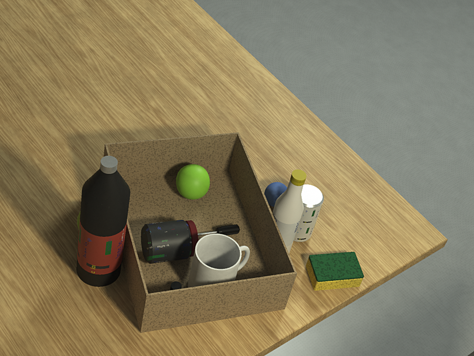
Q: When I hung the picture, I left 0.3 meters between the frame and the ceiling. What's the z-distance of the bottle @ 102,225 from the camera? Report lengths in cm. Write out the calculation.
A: Real size: about 8.6 cm
Edge pixels: (80, 218), (126, 223)
Size in the image = sqrt((126 - 80)^2 + (223 - 218)^2) = 46 px
Focal length: about 900 px
Depth = focal length * real size / size in the image = 900 * 8.6 / 46 = 168.3 cm
